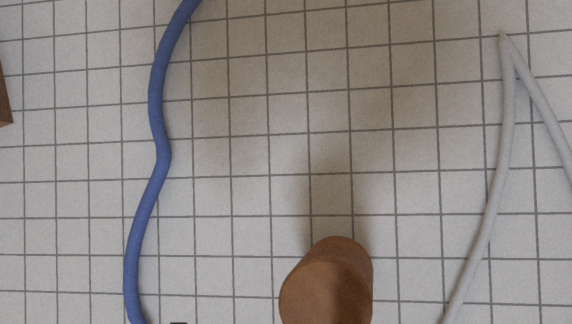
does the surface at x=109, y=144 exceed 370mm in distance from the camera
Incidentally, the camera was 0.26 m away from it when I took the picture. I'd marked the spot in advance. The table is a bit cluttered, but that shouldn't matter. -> No
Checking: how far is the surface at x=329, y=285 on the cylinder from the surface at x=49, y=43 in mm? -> Approx. 222mm
